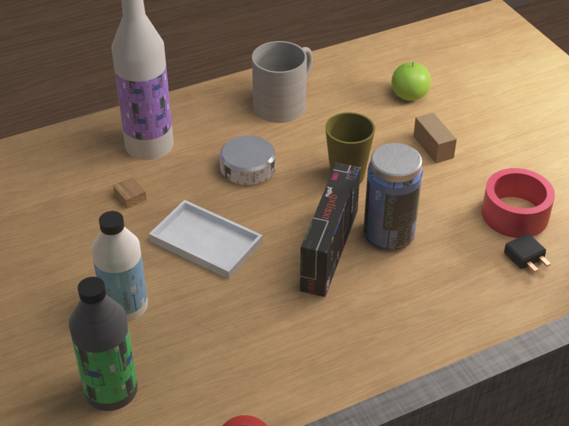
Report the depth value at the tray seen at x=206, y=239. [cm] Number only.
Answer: 145.6
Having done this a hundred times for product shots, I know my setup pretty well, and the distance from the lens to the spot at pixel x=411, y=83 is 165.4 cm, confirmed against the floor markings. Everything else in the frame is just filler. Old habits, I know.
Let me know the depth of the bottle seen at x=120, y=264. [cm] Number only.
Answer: 127.3
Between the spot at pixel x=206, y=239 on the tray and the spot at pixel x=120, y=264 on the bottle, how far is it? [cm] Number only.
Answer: 20.7
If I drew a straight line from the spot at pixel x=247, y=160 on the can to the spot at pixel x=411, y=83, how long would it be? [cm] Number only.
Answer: 31.8
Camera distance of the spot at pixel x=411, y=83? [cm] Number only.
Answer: 165.4
